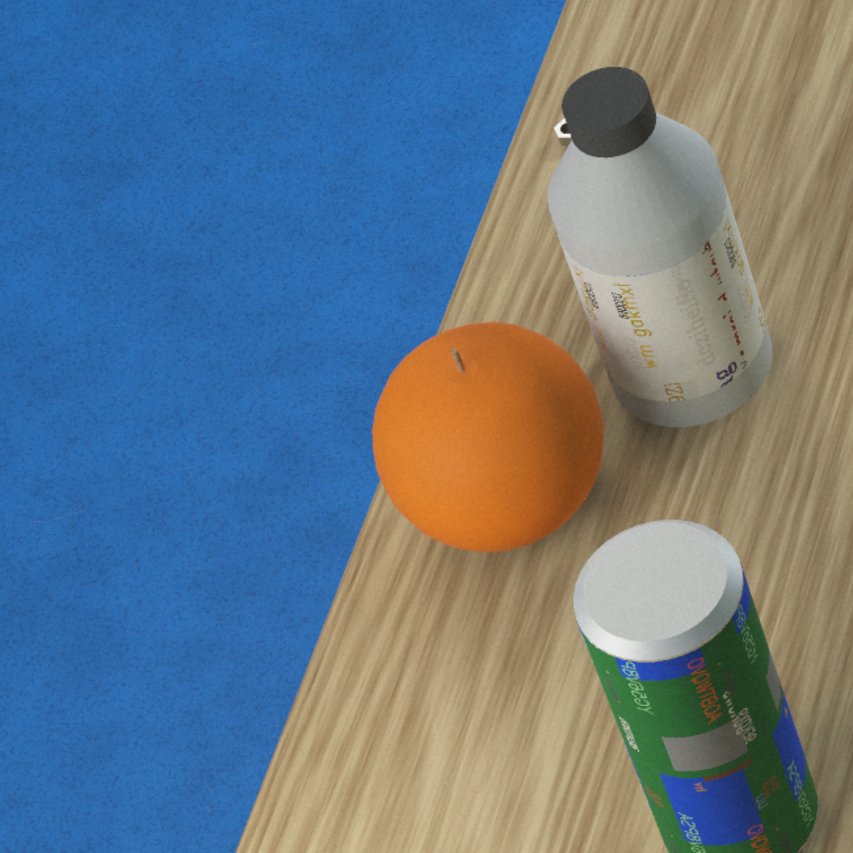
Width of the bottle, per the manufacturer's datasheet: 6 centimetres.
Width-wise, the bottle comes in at 6 centimetres.
